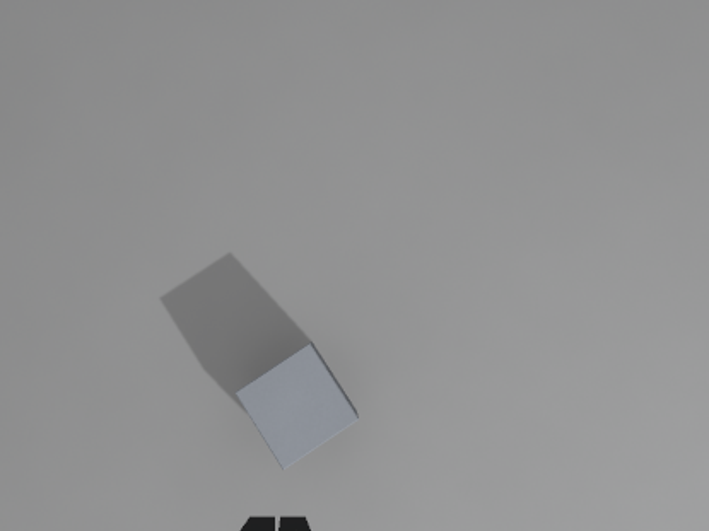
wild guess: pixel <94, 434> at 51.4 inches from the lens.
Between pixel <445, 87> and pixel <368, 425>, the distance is 4 inches.
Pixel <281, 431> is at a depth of 7.8 inches.
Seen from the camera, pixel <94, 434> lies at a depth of 8.7 inches.
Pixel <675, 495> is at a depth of 8.8 inches.
